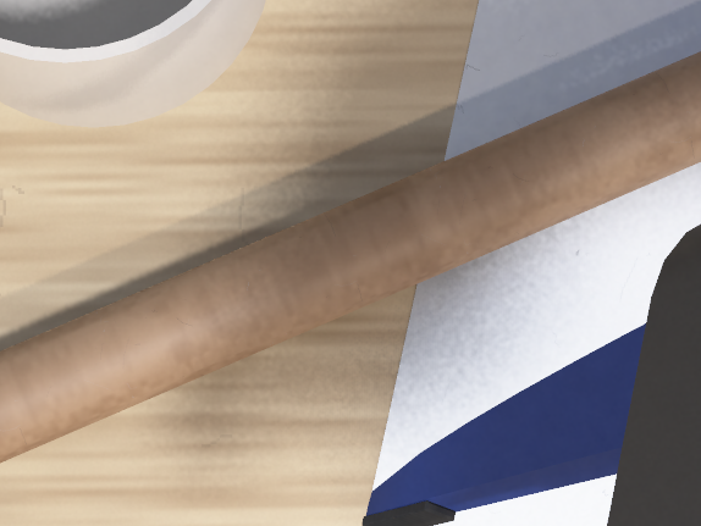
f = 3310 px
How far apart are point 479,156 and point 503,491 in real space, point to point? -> Roughly 23.2 cm.
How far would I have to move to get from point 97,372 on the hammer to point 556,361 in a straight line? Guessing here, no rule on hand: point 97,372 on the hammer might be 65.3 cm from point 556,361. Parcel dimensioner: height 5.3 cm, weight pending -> They're about 11.4 cm apart.
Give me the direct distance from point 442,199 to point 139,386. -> It's about 8.5 cm.
